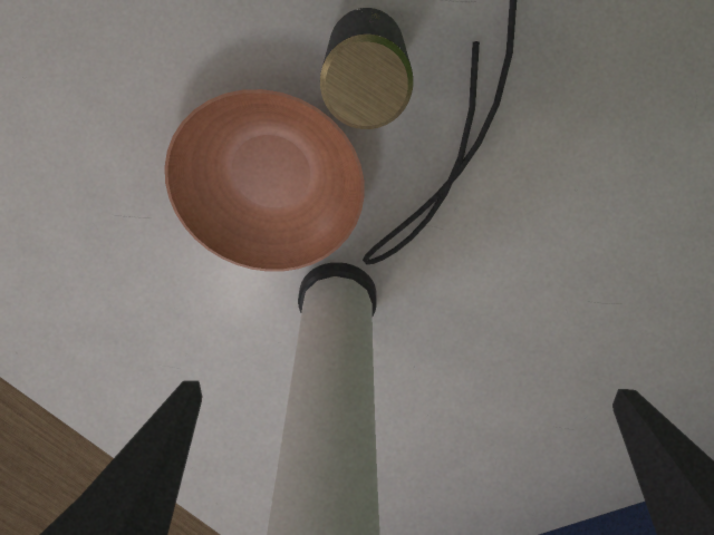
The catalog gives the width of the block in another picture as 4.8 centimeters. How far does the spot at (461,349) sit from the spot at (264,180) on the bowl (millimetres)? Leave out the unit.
321
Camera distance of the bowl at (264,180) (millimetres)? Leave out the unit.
551
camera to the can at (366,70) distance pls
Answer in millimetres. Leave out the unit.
376
